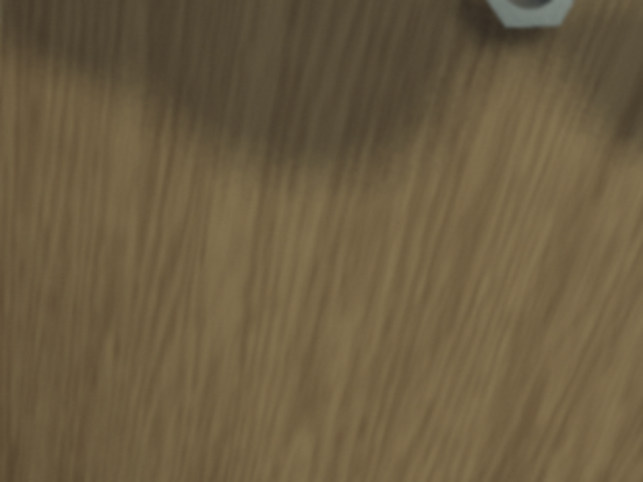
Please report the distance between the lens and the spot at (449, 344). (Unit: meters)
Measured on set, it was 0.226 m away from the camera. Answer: 0.226 m.
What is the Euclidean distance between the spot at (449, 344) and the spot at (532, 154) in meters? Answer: 0.045 m.
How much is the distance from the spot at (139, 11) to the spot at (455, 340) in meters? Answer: 0.086 m.
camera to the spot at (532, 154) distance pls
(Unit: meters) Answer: 0.2 m.
